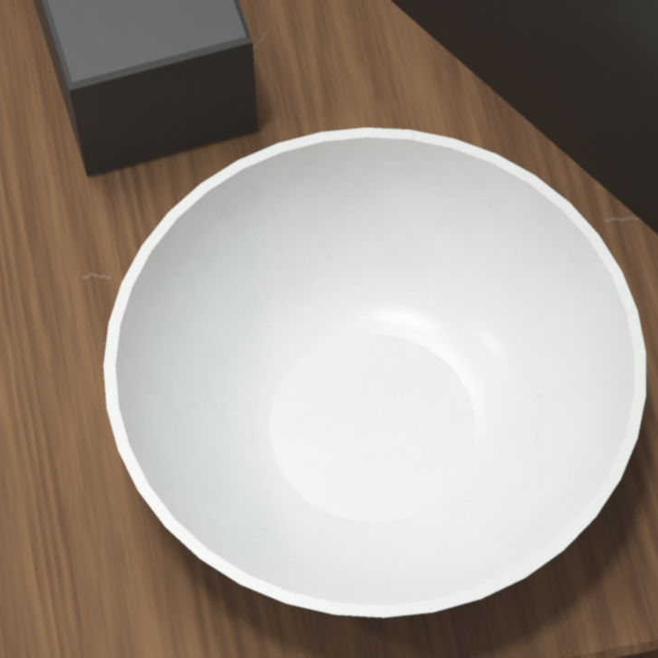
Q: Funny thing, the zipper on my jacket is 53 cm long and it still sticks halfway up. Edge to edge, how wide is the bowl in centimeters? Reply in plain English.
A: The span of the bowl from edge to edge is 14.2 cm.
